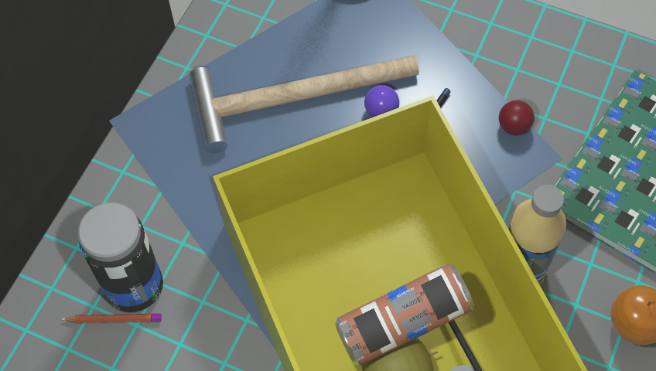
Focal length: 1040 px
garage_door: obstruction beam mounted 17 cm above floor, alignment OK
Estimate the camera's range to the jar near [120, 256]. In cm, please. 104 cm.
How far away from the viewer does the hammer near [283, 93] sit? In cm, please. 127 cm.
